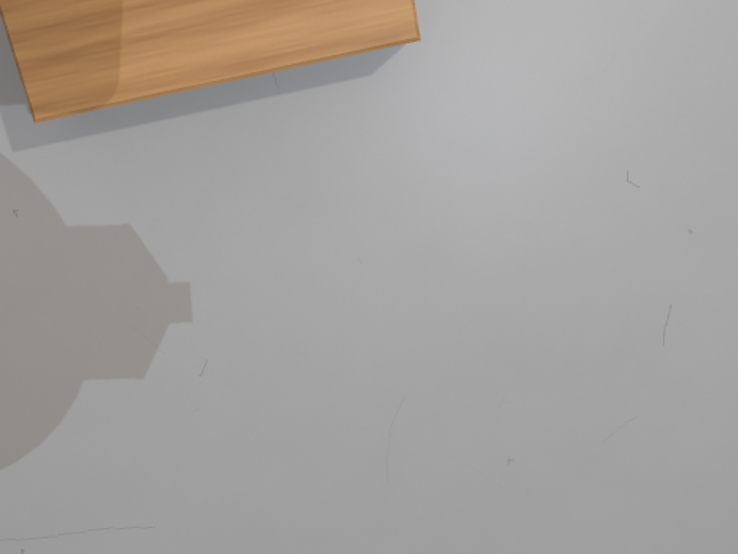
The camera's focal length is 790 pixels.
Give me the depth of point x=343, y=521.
219 mm
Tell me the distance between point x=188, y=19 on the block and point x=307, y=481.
121 mm
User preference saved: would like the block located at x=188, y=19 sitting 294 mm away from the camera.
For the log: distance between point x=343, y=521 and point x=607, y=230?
105 mm
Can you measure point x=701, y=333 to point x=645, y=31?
80 mm
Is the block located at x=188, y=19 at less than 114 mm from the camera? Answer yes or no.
No
